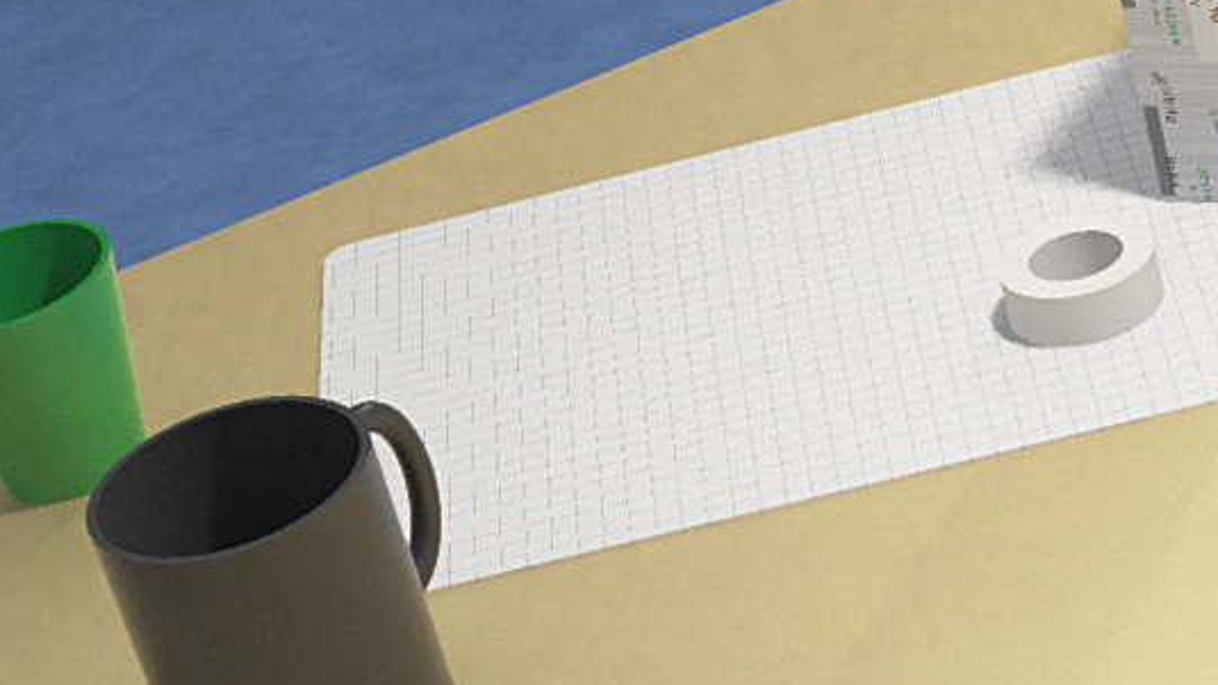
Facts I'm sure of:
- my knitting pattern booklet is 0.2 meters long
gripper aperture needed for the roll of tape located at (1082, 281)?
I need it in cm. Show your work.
Distance from the camera: about 136.6 cm
Edges: (1004, 300), (1157, 262)
Span in pixels = sqrt((1157 - 1004)^2 + (300 - 262)^2) = 158 px
Focal length: about 4200 px
True span = distance from the camera * span in pixels / focal length = 136.6 * 158 / 4200 = 5.1 cm
